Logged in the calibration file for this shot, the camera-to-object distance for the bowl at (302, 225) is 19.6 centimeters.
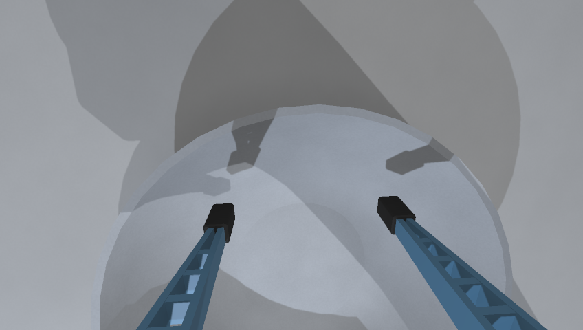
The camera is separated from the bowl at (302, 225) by 19.6 centimeters.
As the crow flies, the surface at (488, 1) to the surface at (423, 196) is 14.3 centimeters.
